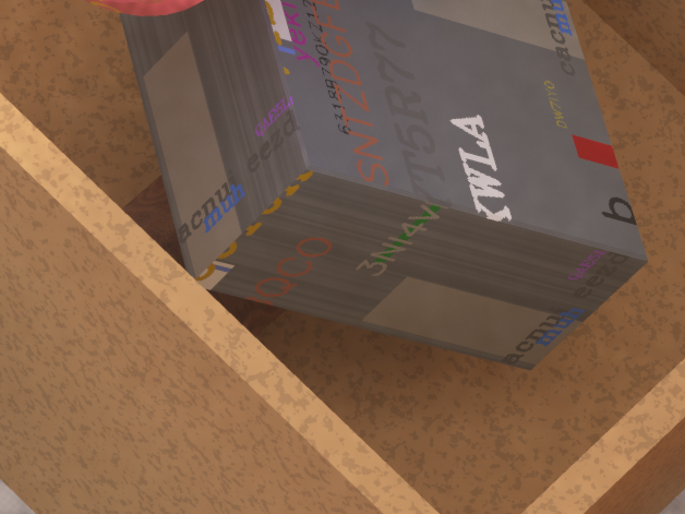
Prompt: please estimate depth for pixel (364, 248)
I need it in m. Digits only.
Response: 1.27

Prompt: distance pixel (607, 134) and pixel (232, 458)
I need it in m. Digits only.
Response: 0.14

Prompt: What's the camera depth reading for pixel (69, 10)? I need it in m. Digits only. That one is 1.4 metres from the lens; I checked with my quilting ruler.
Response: 1.4

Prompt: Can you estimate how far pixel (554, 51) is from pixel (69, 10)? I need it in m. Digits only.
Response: 0.12

